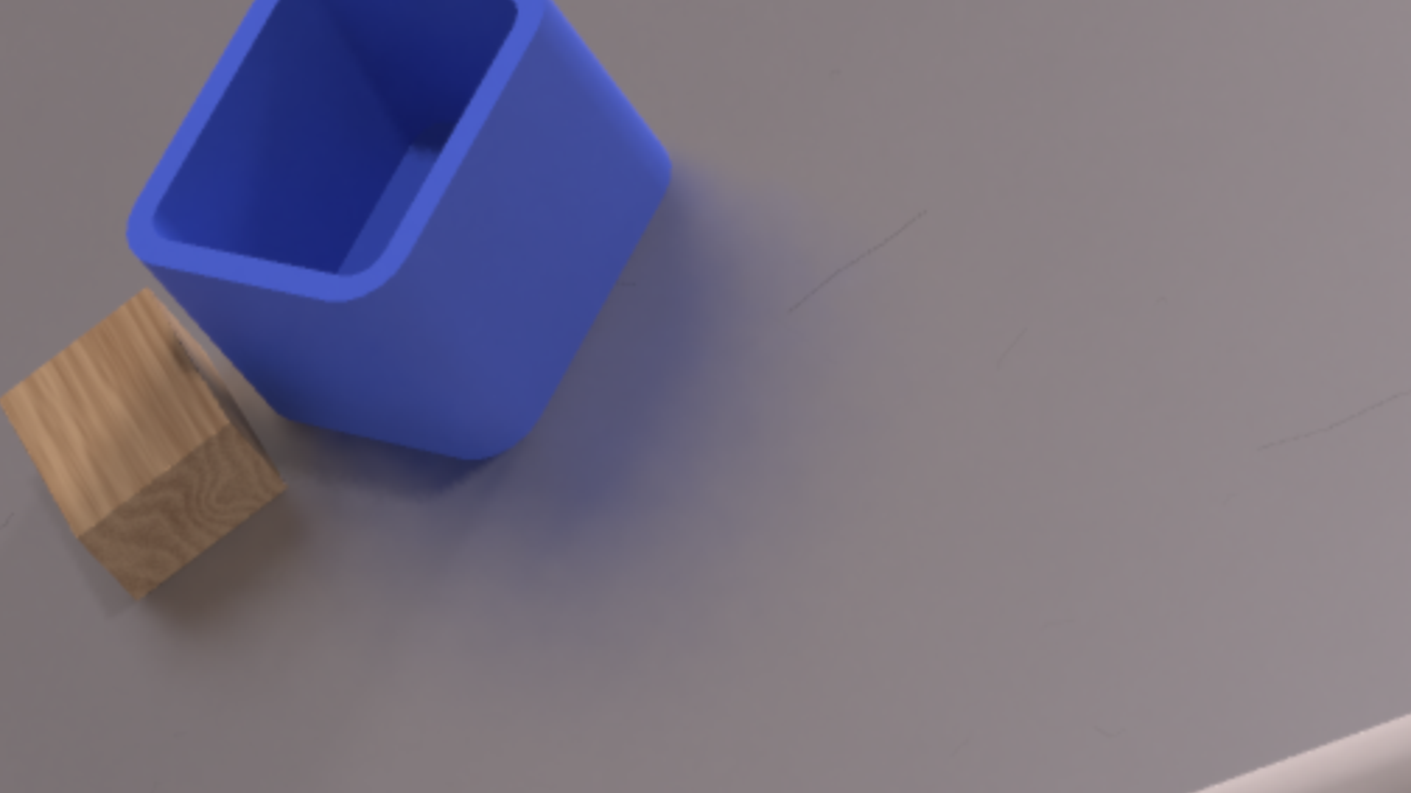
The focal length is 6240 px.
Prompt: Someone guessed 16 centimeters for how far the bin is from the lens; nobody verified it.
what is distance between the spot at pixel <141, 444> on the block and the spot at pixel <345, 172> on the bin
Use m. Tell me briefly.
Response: Somewhere around 0.1 m.

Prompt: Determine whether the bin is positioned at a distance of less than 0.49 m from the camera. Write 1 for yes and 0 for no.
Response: 0

